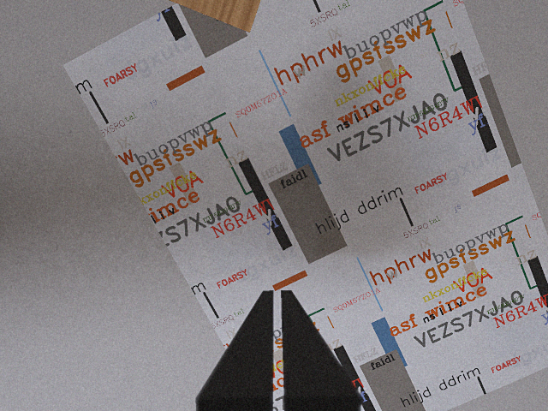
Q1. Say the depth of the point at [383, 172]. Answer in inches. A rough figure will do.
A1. 7

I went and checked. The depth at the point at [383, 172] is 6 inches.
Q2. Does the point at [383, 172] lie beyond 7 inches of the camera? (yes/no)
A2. No

